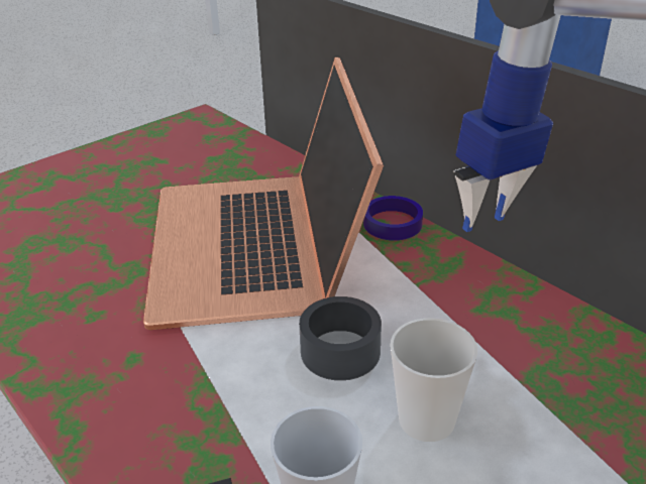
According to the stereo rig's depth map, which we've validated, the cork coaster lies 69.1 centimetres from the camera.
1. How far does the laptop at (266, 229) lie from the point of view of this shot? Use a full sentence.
In camera coordinates, the laptop at (266, 229) has a depth of 107.7 centimetres.
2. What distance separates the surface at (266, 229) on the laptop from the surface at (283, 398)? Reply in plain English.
Straight-line distance, the surface at (266, 229) on the laptop to the surface at (283, 398): 33.7 centimetres.
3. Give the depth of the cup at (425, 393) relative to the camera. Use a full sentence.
In camera coordinates, the cup at (425, 393) has a depth of 70 centimetres.
